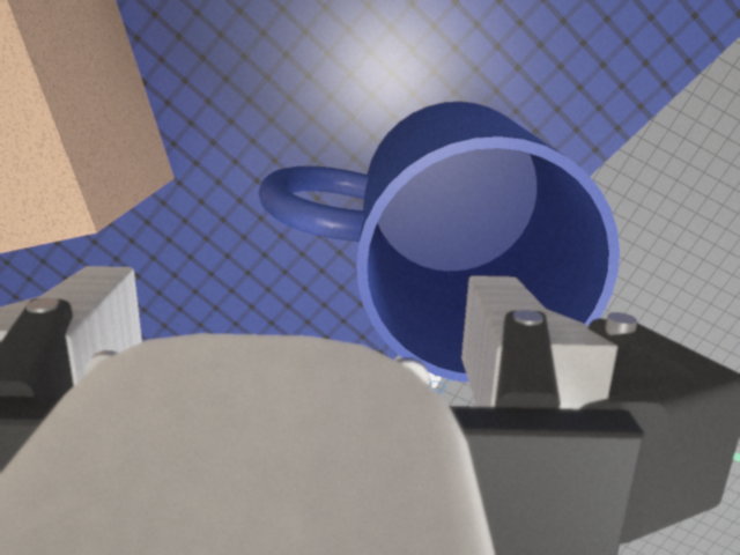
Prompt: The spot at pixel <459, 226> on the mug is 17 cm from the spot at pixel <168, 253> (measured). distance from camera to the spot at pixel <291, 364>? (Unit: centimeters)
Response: 8

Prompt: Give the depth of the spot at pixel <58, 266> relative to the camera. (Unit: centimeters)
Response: 38

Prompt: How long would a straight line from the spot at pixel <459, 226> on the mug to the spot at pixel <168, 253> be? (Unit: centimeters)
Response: 17

